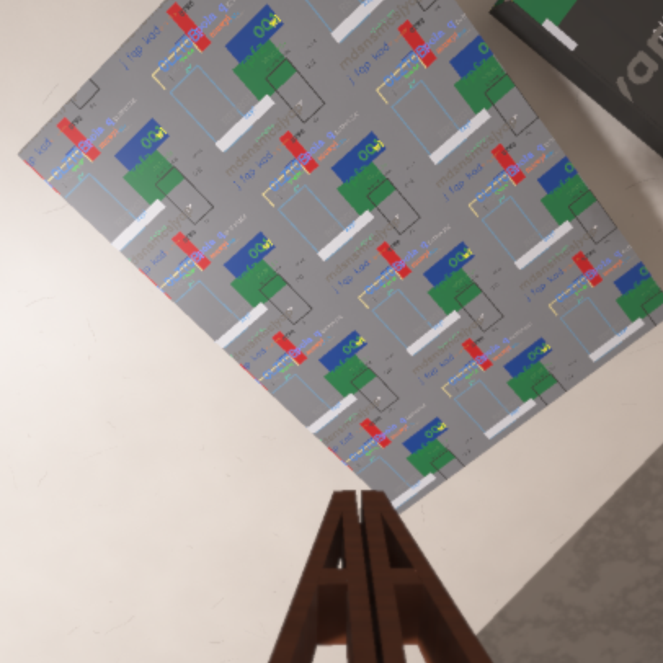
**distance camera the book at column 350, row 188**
Around 194 mm.

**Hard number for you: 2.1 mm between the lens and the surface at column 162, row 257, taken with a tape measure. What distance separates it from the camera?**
I think there's been a mix-up: it looks like 199 mm, not 2.1 mm.

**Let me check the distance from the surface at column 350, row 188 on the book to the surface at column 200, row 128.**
Around 55 mm.

